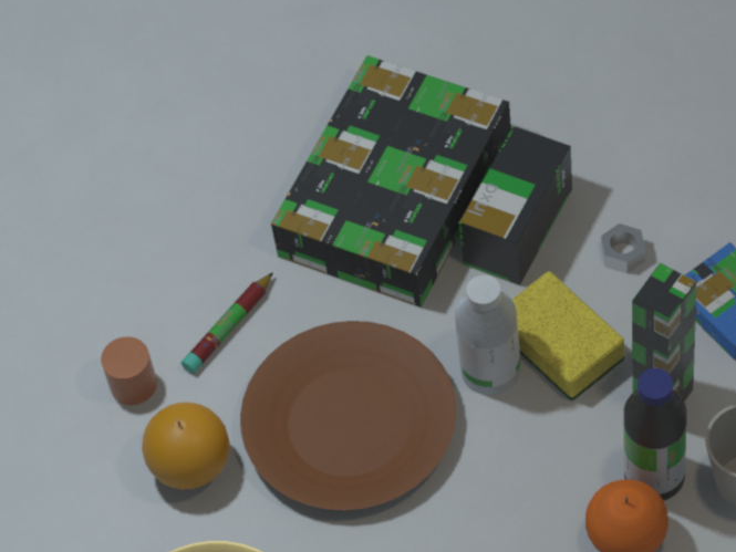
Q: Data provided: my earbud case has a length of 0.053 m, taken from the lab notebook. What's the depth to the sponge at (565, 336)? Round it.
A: The depth of the sponge at (565, 336) is 2.5 m.
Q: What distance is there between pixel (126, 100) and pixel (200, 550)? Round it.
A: The Euclidean distance from pixel (126, 100) to pixel (200, 550) measures 0.5 m.
